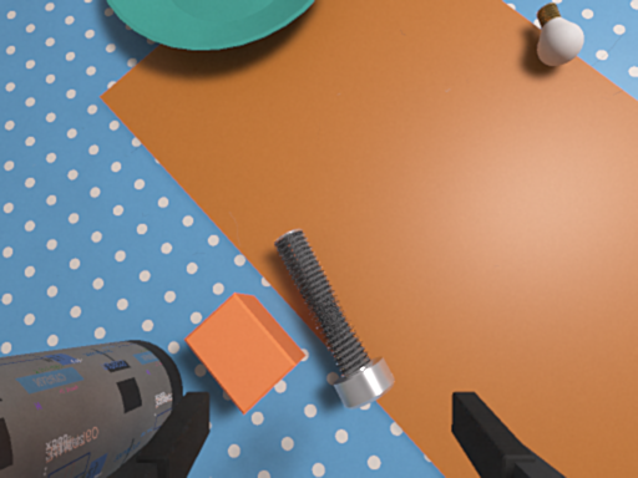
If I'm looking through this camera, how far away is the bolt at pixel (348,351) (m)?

The scene depth at the bolt at pixel (348,351) is 0.201 metres.

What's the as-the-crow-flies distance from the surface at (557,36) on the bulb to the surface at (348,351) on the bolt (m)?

Taking depth into account, the surface at (557,36) on the bulb and the surface at (348,351) on the bolt are 0.225 metres apart.

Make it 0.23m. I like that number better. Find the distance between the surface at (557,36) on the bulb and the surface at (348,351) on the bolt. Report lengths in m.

The 3D distance between the surface at (557,36) on the bulb and the surface at (348,351) on the bolt comes to 0.225 metres.

